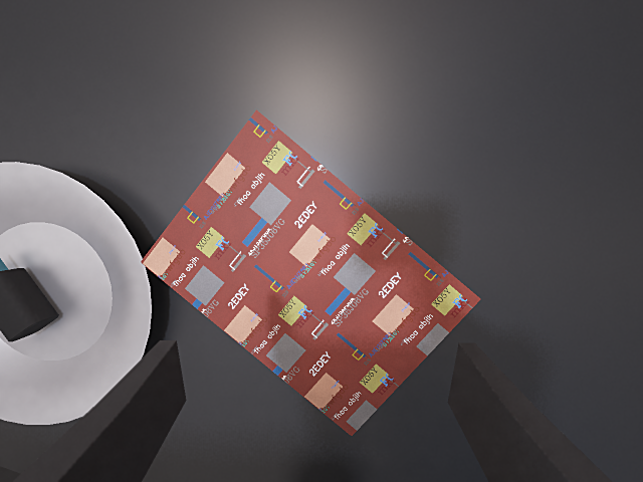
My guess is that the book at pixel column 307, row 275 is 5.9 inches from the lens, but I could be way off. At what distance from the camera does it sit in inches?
6.7
